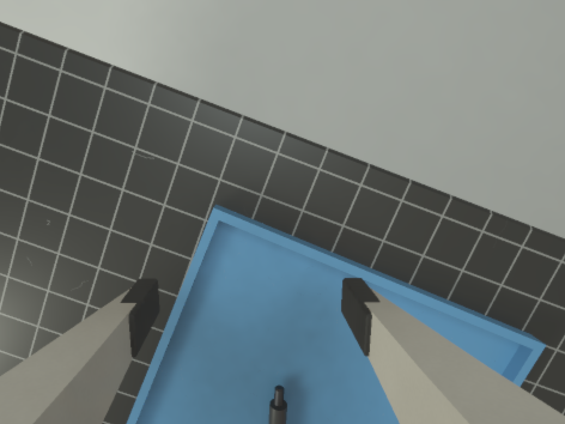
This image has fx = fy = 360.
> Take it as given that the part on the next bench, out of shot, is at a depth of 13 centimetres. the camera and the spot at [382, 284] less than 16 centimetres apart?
No
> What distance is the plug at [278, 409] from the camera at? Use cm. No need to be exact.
20
